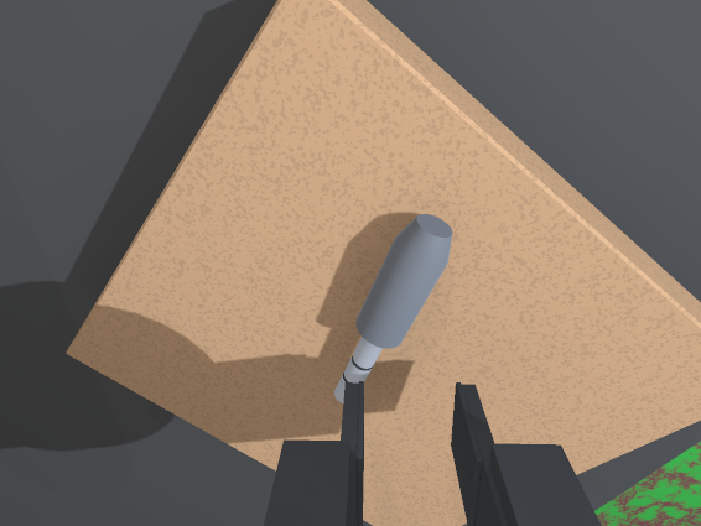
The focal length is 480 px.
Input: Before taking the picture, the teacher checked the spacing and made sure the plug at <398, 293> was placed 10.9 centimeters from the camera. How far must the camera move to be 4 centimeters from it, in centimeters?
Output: 6.9 centimeters
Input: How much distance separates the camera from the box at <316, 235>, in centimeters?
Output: roughly 11.9 centimeters
